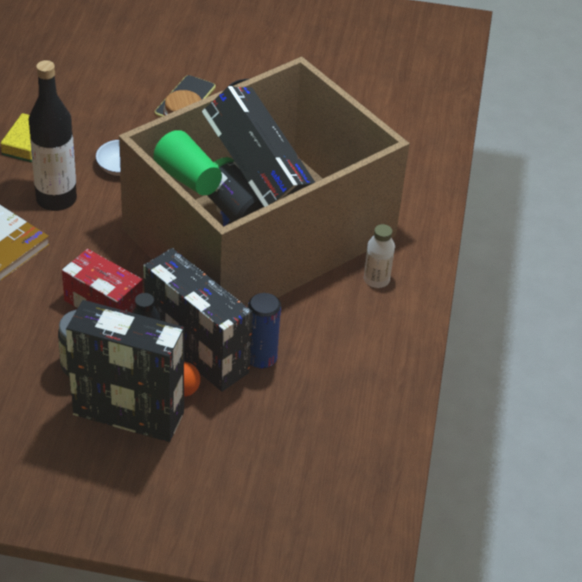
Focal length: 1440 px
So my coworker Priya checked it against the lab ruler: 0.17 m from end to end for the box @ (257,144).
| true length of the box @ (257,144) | 0.17 m. |
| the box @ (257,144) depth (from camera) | 1.93 m. |
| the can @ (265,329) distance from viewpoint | 1.87 m. |
